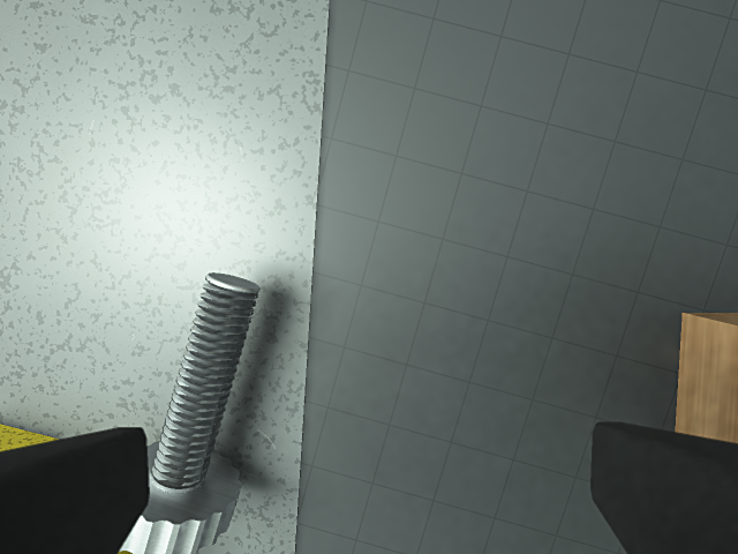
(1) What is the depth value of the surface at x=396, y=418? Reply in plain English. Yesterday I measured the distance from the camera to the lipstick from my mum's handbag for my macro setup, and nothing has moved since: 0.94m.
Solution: Relative to the camera, the surface at x=396, y=418 sits at a depth of 0.177m.
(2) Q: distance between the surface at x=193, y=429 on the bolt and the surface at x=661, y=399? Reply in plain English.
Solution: The surface at x=193, y=429 on the bolt and the surface at x=661, y=399 are 0.184m apart.
